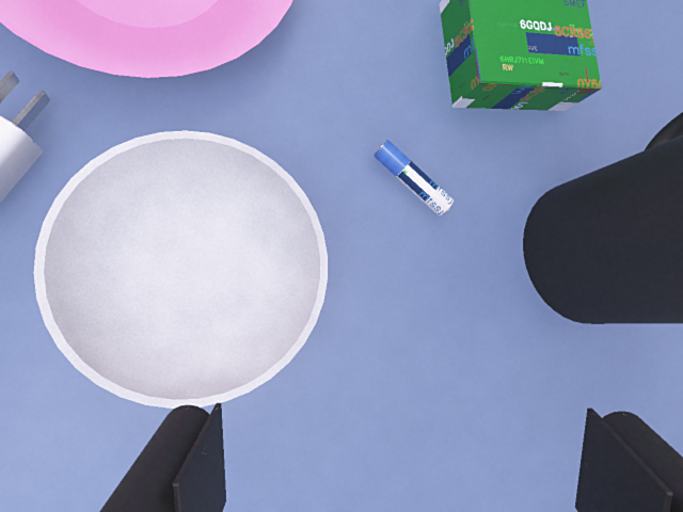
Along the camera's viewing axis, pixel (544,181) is 25.8 centimeters out.
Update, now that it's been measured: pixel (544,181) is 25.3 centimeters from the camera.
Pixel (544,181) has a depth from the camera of 25.3 centimeters.
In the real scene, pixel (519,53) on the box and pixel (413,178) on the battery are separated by 7.9 centimeters, point to point.
